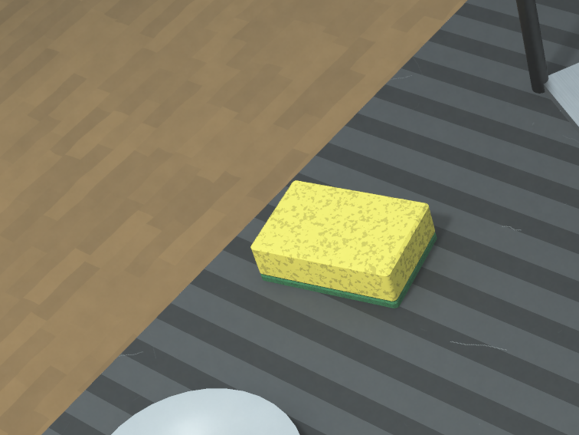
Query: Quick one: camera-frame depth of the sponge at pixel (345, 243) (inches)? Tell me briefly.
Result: Looks like 42 inches.
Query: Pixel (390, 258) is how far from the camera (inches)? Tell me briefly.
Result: About 41.2 inches from the camera.
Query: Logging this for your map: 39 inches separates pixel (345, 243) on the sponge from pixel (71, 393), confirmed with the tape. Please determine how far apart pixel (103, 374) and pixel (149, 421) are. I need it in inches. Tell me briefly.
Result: 3.1 inches
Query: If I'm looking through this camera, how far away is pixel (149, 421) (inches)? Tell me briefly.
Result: The camera is 43.3 inches from pixel (149, 421).
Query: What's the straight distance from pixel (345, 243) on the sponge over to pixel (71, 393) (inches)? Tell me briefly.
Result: You said it's 39 inches.
